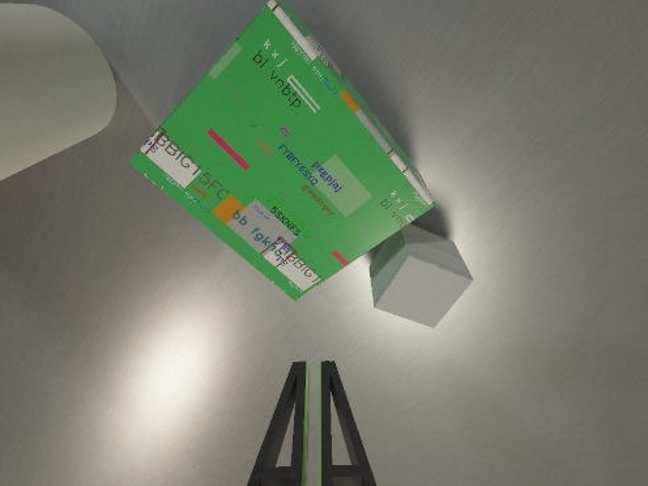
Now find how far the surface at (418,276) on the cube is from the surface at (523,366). 6.9 inches
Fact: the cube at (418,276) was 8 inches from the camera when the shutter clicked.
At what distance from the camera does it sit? 8 inches
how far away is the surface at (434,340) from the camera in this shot 11.4 inches
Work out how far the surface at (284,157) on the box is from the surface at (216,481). 16.8 inches
